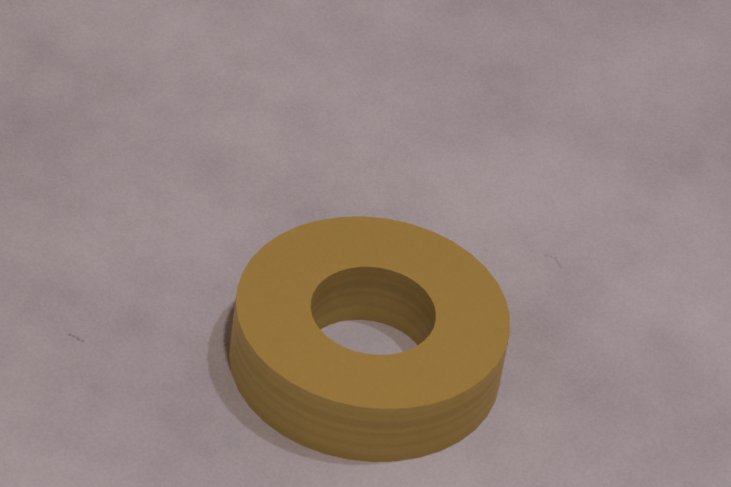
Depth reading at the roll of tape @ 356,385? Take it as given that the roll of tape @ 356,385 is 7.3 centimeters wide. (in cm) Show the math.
True span = 7.3 cm, as given
Endpoints: (233, 321), (504, 356)
Span in the image = √((504 - 233)² + (356 - 321)²) = 273 px
Focal length ≈ 3950 px
Distance = focal length · true span / span in the image = 3950 · 7.3 / 273 = 105.6 cm
